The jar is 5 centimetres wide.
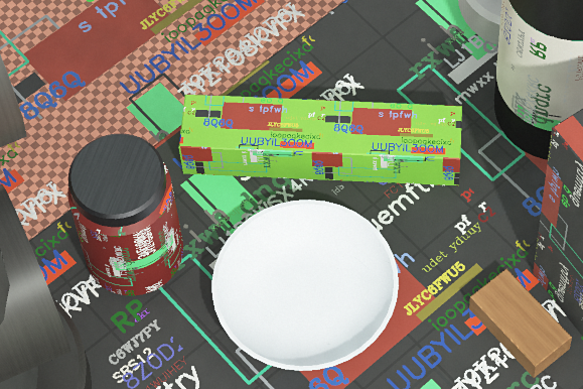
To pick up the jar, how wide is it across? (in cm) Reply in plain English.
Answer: In reality, the jar is 5 centimetres wide.
